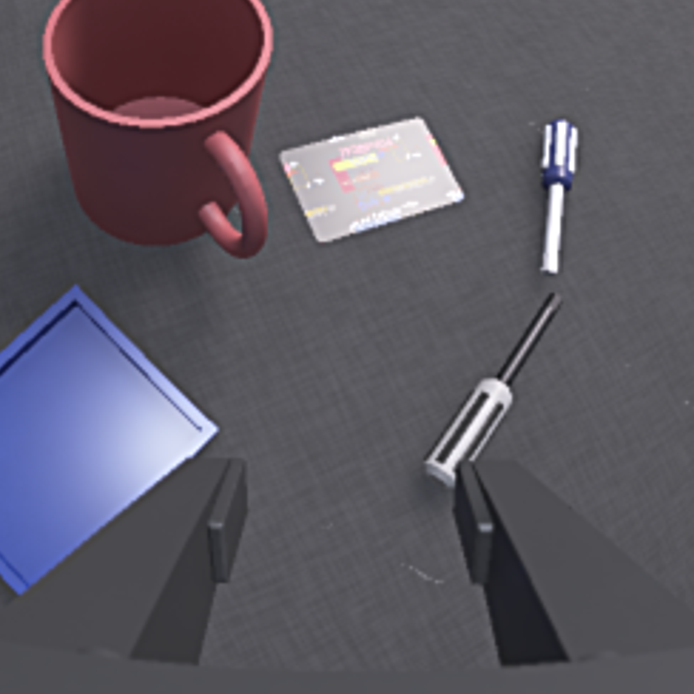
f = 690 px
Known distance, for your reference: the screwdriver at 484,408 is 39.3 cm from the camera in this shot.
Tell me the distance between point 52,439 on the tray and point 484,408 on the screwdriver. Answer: 24.3 cm.
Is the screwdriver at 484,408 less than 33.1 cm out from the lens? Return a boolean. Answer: False
